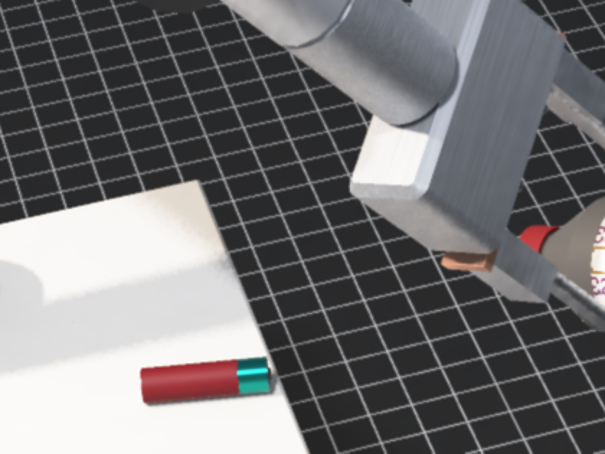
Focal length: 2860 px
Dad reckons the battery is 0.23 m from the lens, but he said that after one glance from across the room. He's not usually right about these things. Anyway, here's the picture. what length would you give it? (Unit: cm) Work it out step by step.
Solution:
Depth: about 145.0 cm
Edges: (140, 385), (269, 373)
Size in pixels = sqrt((269 - 140)^2 + (385 - 373)^2) = 130 px
True size = depth * size in pixels / focal length = 145.0 * 130 / 2860 = 6.6 cm
